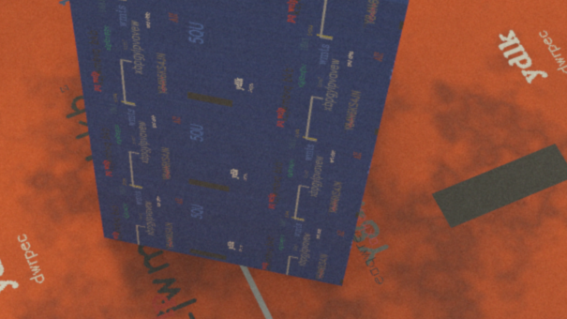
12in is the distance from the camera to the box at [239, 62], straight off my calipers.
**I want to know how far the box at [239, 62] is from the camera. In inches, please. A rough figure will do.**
The answer is 12in.

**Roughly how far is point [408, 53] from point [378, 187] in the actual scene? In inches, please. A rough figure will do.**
2in

